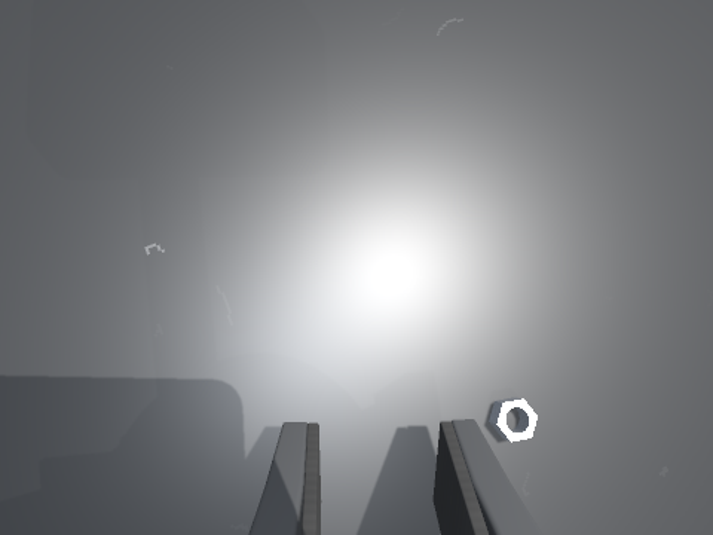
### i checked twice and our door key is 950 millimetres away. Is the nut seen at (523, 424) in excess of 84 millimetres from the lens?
yep

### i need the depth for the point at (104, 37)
roughly 131 millimetres

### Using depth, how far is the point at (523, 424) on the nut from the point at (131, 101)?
roughly 133 millimetres

